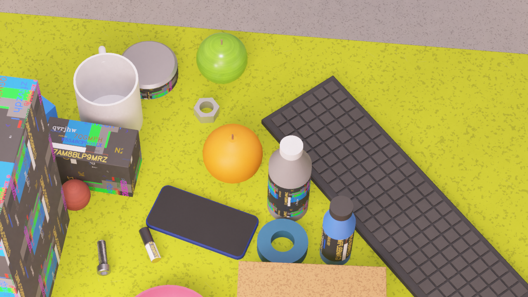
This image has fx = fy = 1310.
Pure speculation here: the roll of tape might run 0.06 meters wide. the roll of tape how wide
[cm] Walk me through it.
Depth ≈ 175.1 cm
Edges: (257, 239), (307, 241)
Apparent span = sqrt((307 - 257)^2 + (241 - 239)^2) = 50 px
True span = depth * apparent span / focal length = 175.1 * 50 / 1310 = 6.7 cm
